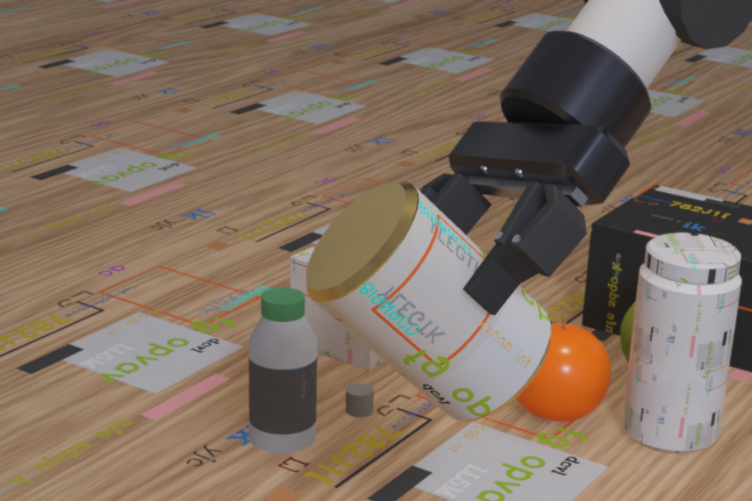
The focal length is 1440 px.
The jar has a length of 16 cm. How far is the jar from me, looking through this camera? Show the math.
Physical size ≈ 16.0 cm (given)
Edge pixels: (665, 451), (696, 234)
Size in the image = √((696 − 665)² + (451 − 234)²) = 219 px
Depth = focal length × physical size / size in the image = 1440 × 16.0 / 219 = 105.2 cm
